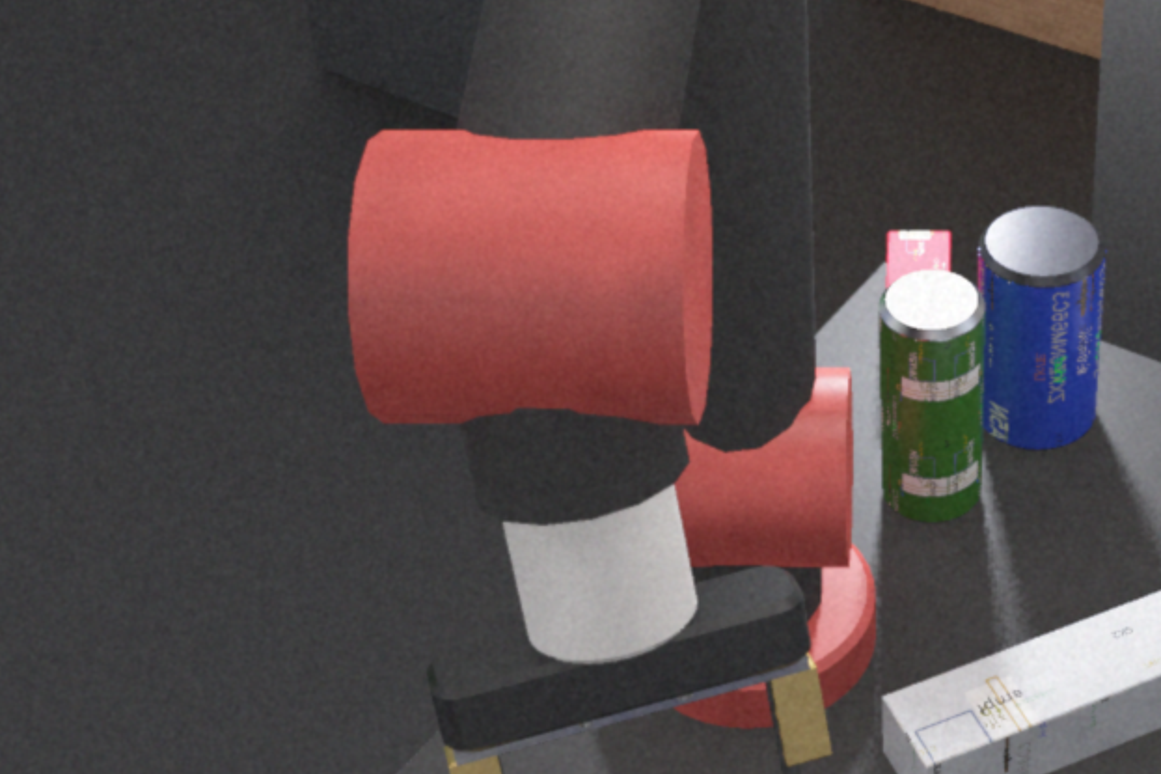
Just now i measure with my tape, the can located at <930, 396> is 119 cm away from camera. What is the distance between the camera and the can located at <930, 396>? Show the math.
Distance ≈ 119.0 cm (as stated)
So the depth is 119.0 cm.
